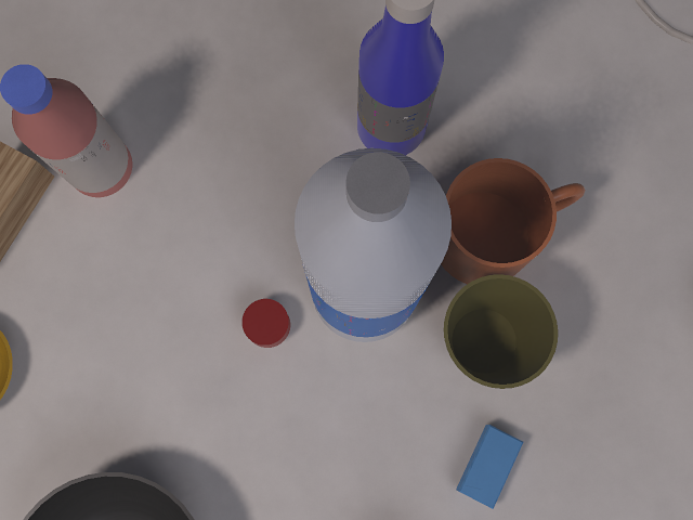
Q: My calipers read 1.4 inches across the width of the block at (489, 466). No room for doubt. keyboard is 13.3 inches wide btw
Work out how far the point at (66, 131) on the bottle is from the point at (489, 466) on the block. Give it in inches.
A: roughly 18.3 inches
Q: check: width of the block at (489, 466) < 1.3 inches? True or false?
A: false
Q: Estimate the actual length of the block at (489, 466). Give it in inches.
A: roughly 2.6 inches
